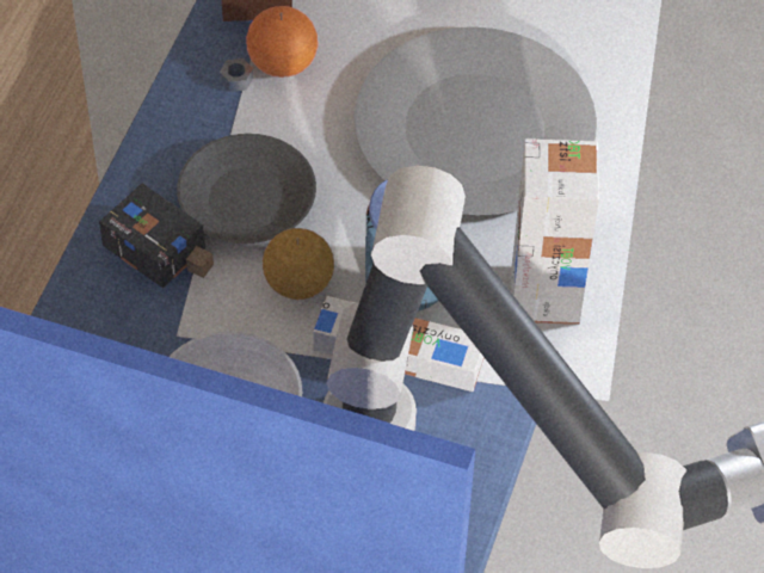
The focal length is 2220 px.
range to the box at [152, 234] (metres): 2.28
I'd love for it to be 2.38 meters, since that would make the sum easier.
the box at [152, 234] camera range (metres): 2.28
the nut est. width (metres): 0.04
